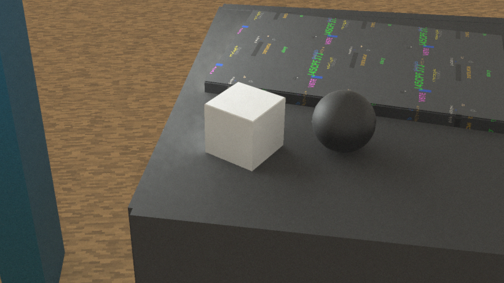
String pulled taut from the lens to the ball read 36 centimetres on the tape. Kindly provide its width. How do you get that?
Depth ≈ 36.0 cm (from the question)
Endpoints: (312, 121), (375, 121)
Size in the image = 375 − 312 = 63 px
Focal length ≈ 660 px
Physical size = depth × size in the image ÷ focal length = 36.0 × 63 ÷ 660 = 3.4 cm
